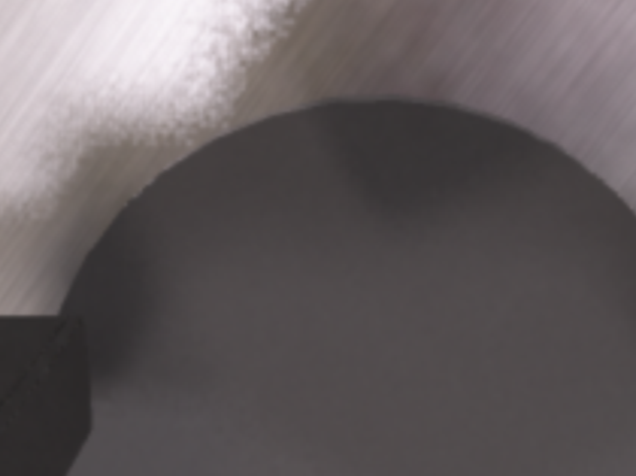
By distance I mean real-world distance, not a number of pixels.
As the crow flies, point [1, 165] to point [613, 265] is 0.08 metres.
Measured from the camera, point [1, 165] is 0.13 metres away.
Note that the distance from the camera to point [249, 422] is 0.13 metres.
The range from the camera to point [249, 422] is 0.13 metres.
